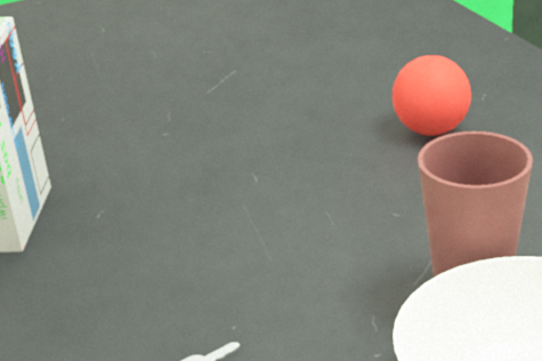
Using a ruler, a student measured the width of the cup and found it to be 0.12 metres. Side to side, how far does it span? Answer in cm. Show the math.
Physical span = 12.0 cm, as given
So the width is 12.0 cm.
